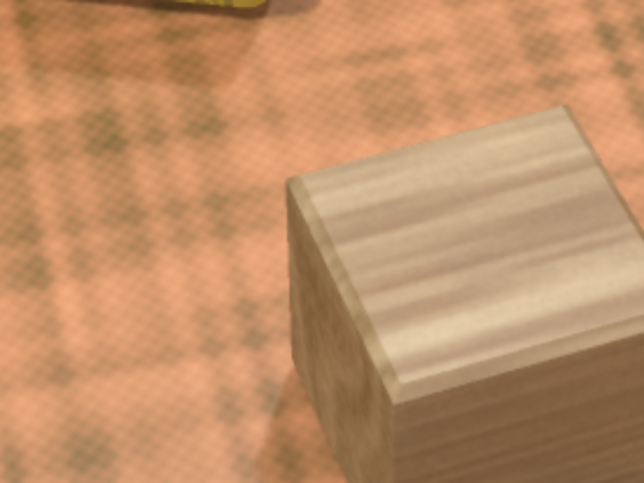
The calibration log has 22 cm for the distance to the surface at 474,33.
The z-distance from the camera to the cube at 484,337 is 17 cm.
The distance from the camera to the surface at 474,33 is 22 cm.
